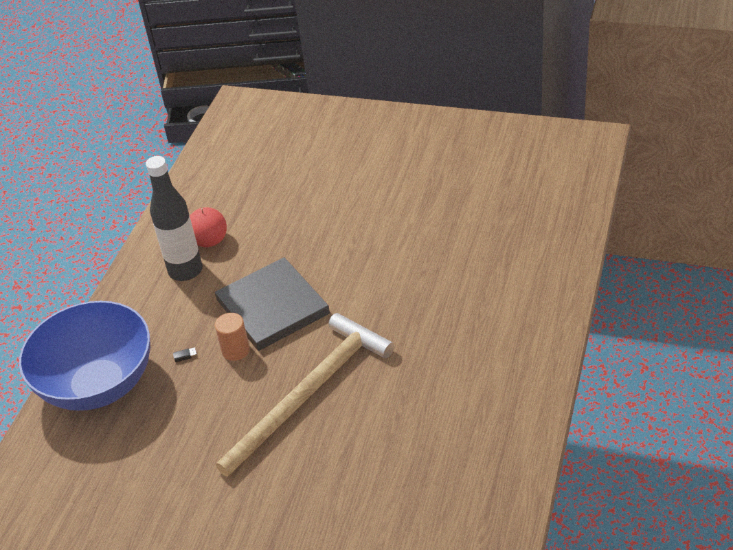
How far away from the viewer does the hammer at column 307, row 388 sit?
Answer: about 1.7 metres
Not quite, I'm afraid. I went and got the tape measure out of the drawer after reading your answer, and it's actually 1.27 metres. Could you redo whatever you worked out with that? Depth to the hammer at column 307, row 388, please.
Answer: 1.27 metres
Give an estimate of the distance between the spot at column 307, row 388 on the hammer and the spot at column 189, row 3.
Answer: about 1.49 metres
